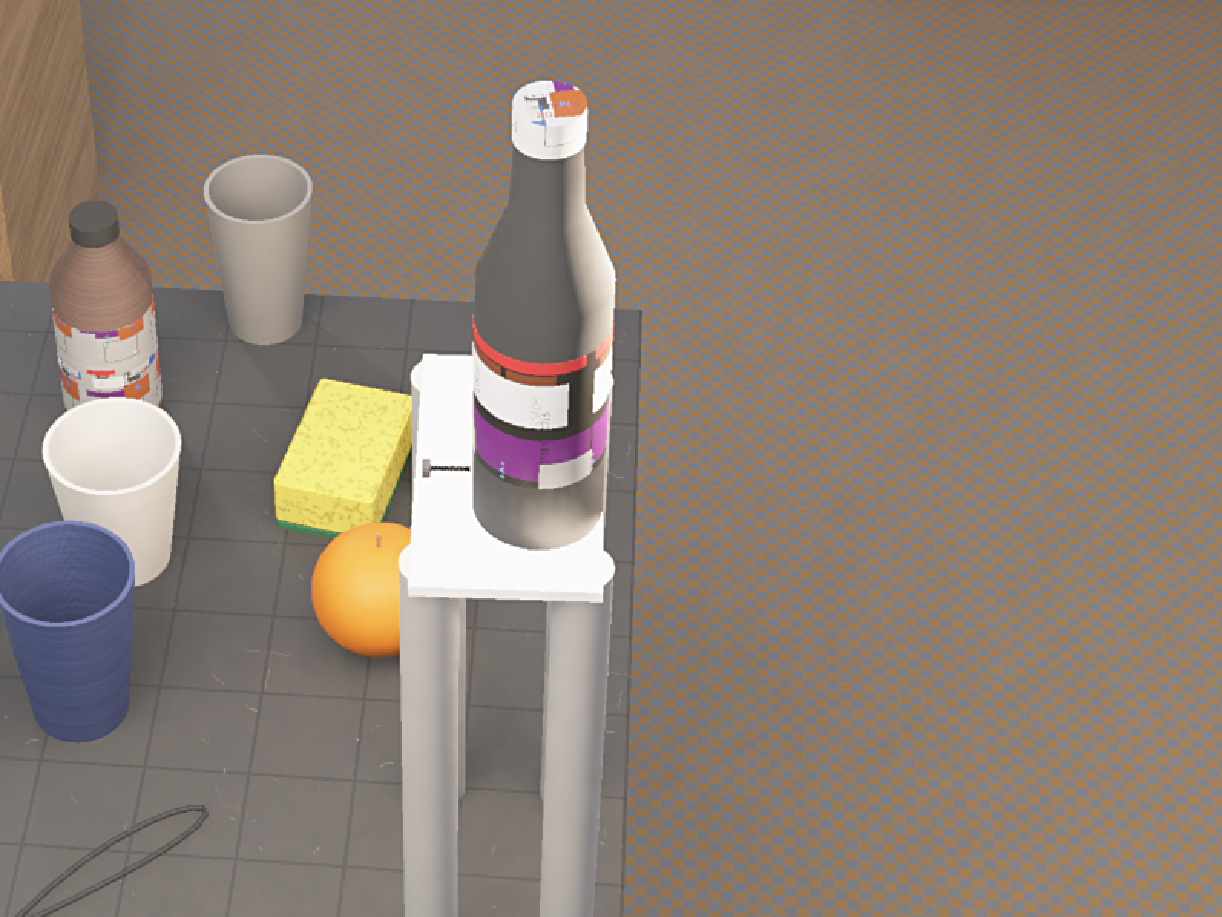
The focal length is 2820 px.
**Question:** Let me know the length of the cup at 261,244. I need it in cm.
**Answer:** approx. 12 cm

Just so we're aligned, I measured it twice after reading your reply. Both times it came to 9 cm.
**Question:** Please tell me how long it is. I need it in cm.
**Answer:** 9 cm

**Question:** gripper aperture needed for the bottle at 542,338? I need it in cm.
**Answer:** approx. 4 cm

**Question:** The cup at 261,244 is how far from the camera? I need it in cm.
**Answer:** approx. 130 cm

